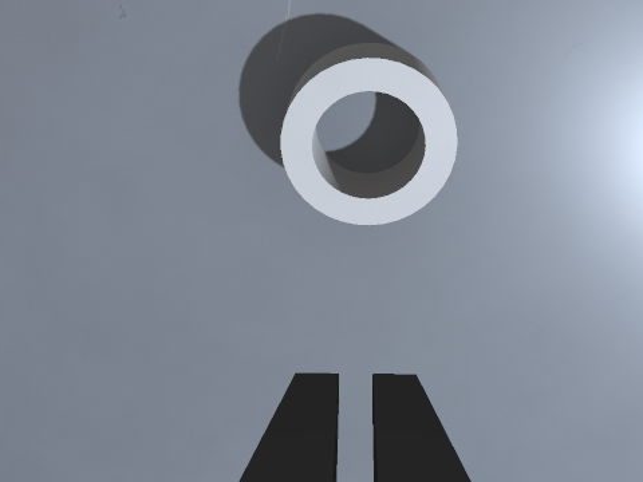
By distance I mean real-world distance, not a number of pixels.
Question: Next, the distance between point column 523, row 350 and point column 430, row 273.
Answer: About 49 mm apart.

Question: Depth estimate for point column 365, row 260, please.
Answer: Close to 218 mm.

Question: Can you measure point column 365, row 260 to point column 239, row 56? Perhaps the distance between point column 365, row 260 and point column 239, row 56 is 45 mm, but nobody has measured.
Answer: Close to 79 mm.

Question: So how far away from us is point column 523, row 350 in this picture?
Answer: Looks like 234 mm.

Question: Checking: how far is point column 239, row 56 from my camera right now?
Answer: Close to 187 mm.

